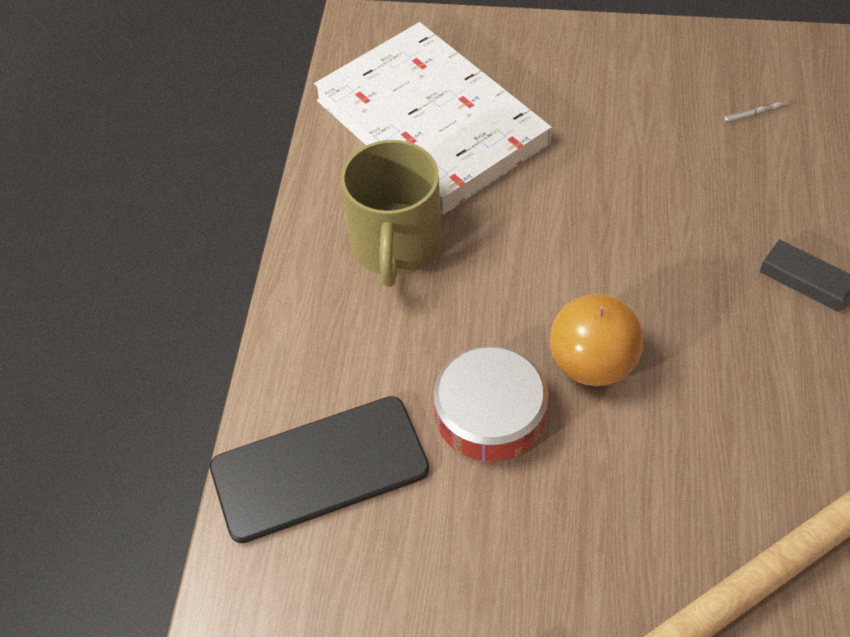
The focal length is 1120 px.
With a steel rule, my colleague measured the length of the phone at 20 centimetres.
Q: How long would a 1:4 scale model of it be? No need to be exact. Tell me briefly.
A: Going by the figure you gave, it's 5 centimetres.
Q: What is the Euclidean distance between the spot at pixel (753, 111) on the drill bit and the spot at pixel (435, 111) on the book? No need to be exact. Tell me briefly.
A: It comes to 38 centimetres.
